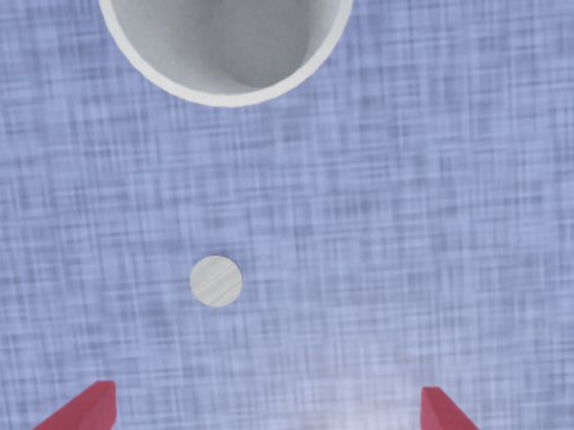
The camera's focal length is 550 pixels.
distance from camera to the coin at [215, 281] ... 9.8 inches
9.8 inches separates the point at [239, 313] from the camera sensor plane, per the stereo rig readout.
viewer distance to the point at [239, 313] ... 9.8 inches
